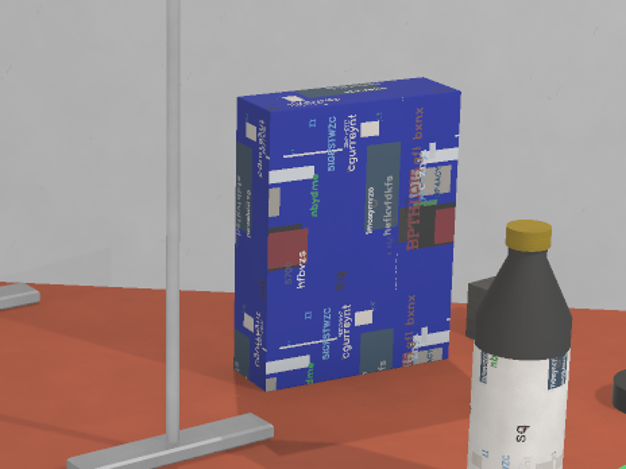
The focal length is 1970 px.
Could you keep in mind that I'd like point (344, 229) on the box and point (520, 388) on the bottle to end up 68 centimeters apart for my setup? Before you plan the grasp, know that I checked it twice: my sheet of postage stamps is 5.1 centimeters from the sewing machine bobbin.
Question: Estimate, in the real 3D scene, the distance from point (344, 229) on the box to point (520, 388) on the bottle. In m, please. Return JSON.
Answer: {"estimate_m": 0.3}

